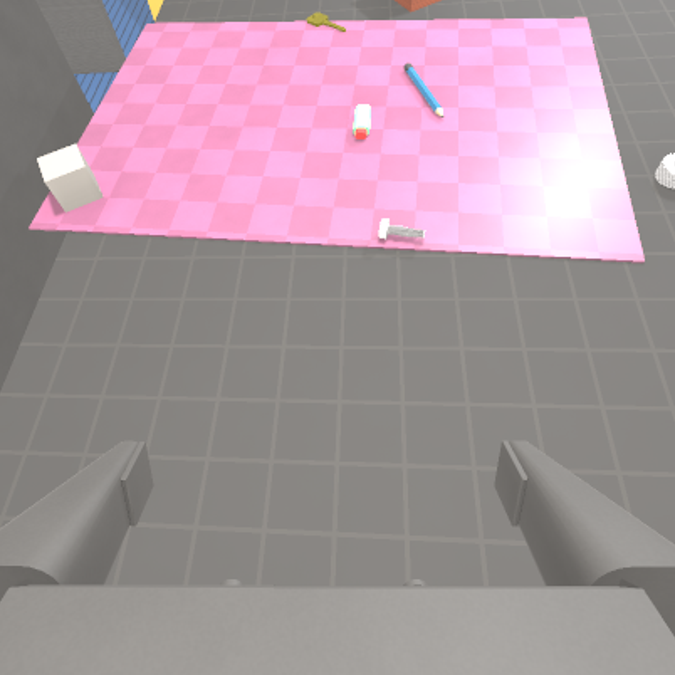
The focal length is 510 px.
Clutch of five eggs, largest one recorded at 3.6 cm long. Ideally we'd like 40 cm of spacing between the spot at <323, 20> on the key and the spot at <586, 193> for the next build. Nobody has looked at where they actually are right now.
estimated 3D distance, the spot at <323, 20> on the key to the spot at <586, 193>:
35.9 cm
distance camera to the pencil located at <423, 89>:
48.6 cm
